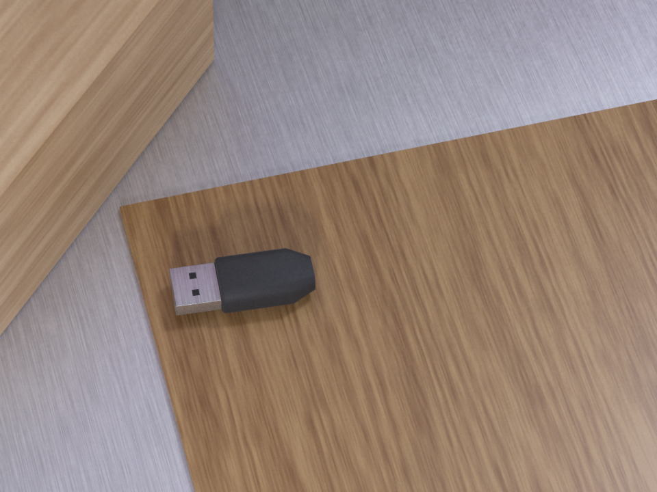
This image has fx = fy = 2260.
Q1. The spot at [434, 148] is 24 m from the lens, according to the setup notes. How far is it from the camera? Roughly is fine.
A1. It looks closer to 24 inches, so I'd double-check that 24 m.

